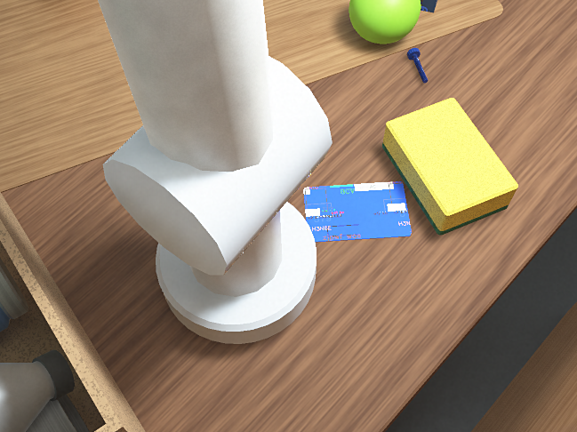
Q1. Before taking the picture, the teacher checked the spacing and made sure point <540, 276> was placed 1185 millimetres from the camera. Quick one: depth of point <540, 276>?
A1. 1185 millimetres

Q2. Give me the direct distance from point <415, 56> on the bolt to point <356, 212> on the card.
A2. Roughly 145 millimetres

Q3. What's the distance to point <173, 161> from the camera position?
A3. Roughly 297 millimetres

